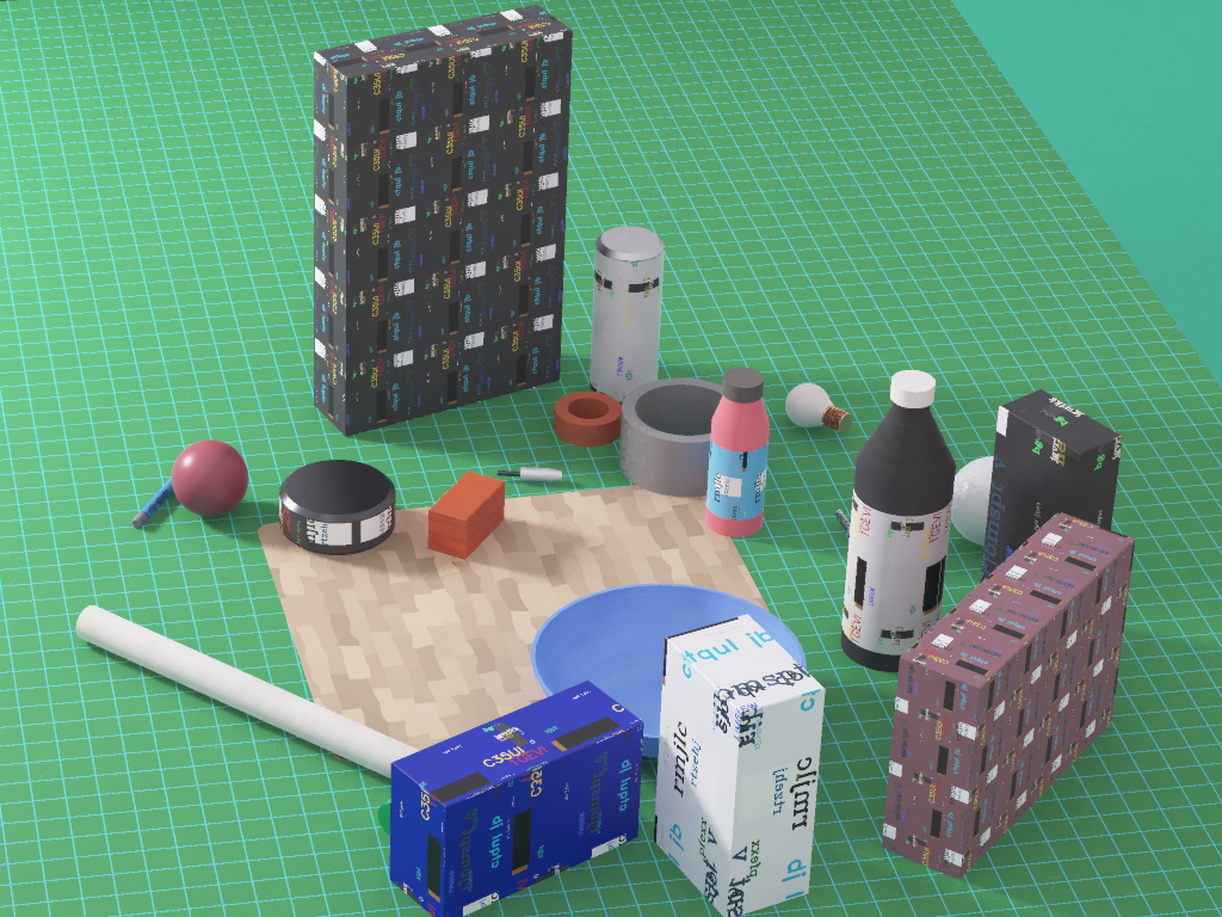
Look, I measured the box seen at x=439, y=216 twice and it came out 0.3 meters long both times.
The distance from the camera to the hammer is 2.5 meters.
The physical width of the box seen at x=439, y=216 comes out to 0.2 meters.
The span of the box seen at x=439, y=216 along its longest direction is 0.3 meters.
